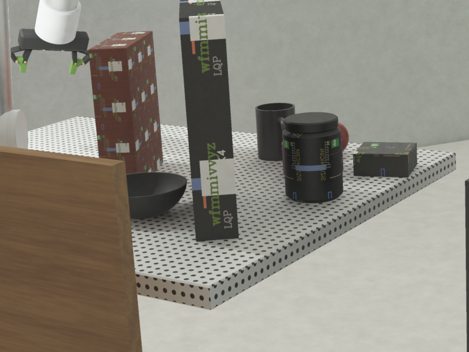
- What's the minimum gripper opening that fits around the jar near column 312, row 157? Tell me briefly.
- Around 0.08 m across.
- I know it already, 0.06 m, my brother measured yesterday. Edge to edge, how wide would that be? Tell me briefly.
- 0.06 m
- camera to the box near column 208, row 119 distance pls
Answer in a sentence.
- It's 1.04 m away.
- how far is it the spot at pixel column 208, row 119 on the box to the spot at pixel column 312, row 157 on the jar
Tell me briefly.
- 0.16 m
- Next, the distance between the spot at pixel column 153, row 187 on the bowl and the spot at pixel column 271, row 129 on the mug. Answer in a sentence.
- It comes to 0.2 m.
